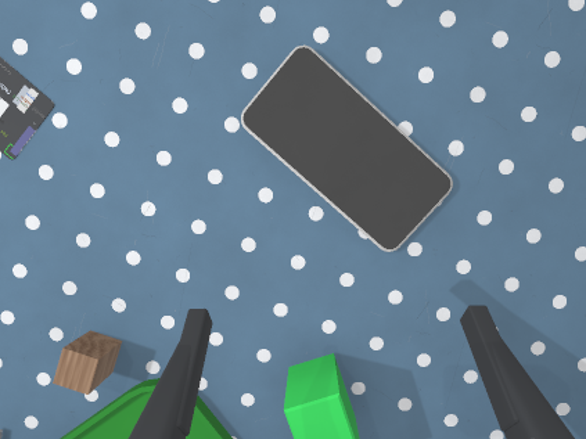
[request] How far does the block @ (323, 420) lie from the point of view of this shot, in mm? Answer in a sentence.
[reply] Along the camera's viewing axis, the block @ (323, 420) is 204 millimetres out.
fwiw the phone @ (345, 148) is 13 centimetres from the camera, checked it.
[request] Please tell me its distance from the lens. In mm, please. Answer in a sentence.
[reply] The camera is separated from the phone @ (345, 148) by 130 millimetres.
